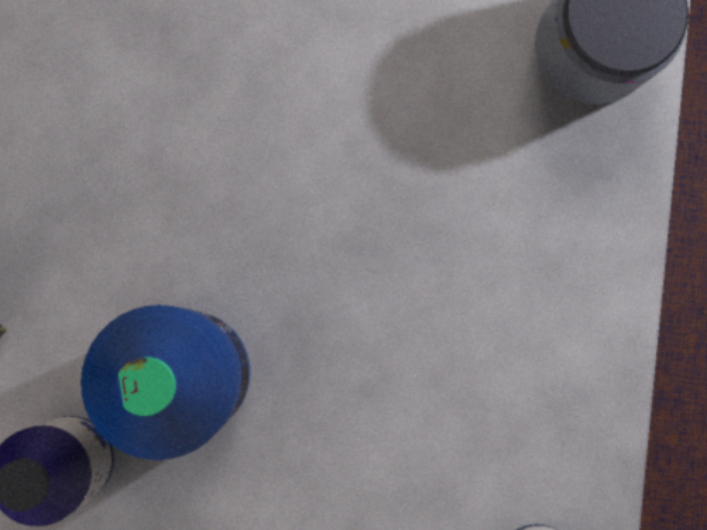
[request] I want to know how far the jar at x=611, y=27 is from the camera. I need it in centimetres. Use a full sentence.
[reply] Measured from the camera, the jar at x=611, y=27 is 104.1 cm away.
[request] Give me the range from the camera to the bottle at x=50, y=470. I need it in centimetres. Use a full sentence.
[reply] The camera depth at the bottle at x=50, y=470 is 96.7 cm.
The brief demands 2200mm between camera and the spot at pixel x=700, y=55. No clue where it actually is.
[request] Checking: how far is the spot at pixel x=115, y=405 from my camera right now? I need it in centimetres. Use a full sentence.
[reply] The range from the camera to the spot at pixel x=115, y=405 is 87.1 cm.
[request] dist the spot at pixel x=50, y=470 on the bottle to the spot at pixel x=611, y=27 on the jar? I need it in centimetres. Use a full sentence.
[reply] The direct distance between the spot at pixel x=50, y=470 on the bottle and the spot at pixel x=611, y=27 on the jar works out to 45.2 cm.
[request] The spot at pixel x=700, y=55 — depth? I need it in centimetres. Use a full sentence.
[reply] The distance between the lens and the spot at pixel x=700, y=55 is 202.5 cm.
